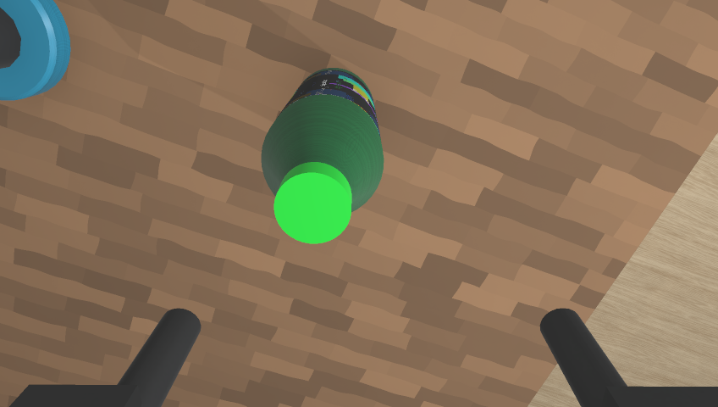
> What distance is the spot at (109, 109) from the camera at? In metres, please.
0.357
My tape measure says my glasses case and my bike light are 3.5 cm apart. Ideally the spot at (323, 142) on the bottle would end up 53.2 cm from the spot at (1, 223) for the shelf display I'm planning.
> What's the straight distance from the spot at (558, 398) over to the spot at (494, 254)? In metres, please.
1.303
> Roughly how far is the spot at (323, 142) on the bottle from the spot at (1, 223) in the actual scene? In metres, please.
0.347
